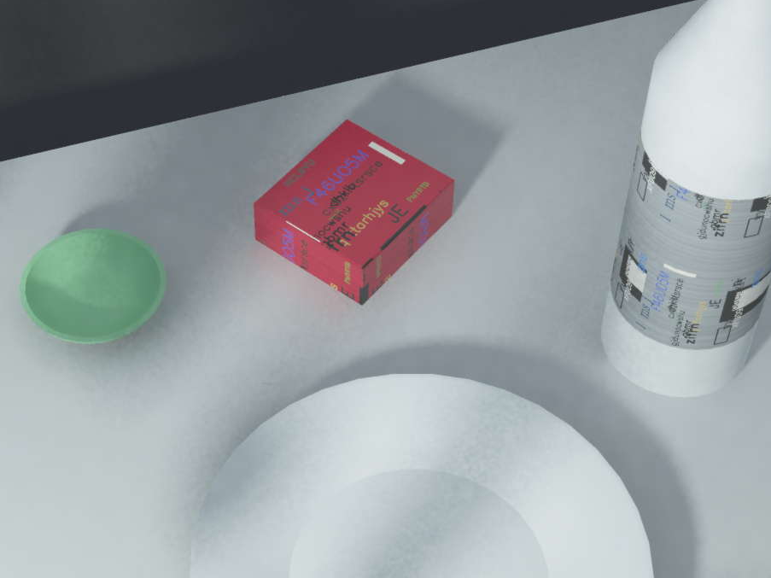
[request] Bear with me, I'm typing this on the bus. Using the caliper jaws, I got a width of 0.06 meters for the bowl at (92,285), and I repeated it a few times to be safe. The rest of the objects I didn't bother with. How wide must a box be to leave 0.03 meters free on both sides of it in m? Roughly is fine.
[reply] Going by the figure you gave, it's 0.12 meters.
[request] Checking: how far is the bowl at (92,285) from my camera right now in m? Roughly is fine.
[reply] 0.74 meters from the camera.
